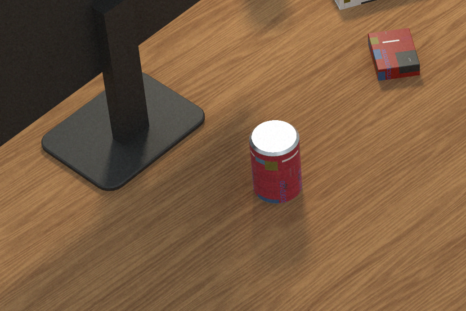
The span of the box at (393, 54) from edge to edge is 0.07 meters.
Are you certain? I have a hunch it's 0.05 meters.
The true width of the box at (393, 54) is 0.07 meters.
